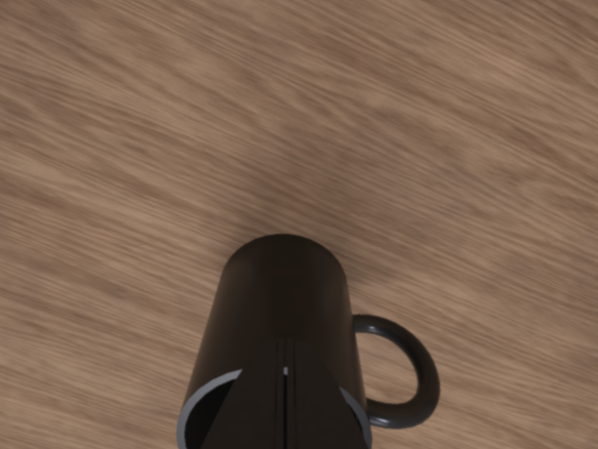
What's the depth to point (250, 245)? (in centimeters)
Approx. 24.9 cm
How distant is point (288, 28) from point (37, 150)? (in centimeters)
Approx. 13.8 cm
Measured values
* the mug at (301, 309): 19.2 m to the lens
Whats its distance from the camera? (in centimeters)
That 19.2 m doesn't fit this picture. I'd estimate 19.2 cm.
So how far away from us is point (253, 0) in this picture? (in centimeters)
Approx. 20.5 cm
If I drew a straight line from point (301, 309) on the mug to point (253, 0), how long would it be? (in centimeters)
Approx. 13.4 cm
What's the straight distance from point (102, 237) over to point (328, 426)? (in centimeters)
Approx. 19.3 cm
